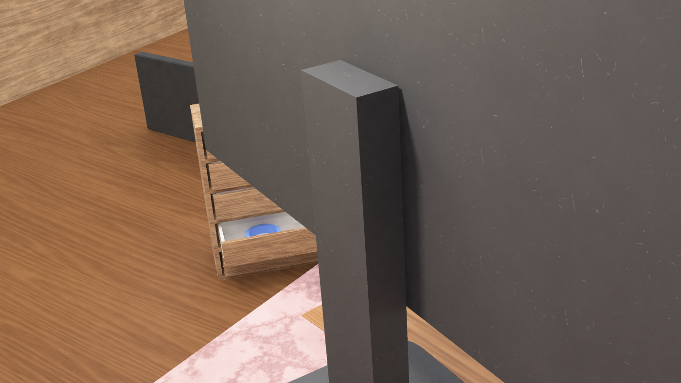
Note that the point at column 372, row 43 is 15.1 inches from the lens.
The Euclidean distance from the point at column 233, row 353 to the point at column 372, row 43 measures 12.1 inches.
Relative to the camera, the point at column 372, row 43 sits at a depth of 15.1 inches.
